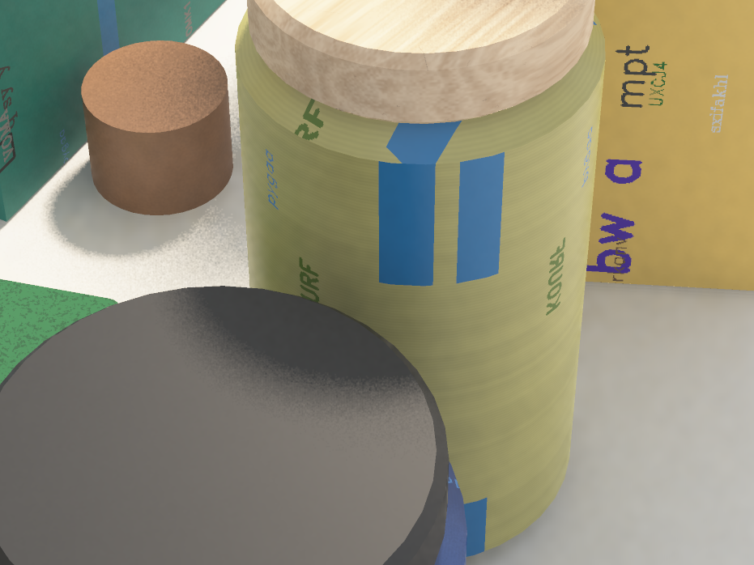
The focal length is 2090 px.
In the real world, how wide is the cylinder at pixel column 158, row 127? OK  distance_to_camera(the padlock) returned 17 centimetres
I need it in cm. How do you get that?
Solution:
Depth ≈ 50.6 cm
Opposite edges: (86, 132), (229, 123)
Apparent size = √((229 - 86)² + (132 - 123)²) = 143 px
Actual size = depth · apparent size / focal length = 50.6 · 143 / 2090 = 3.5 cm
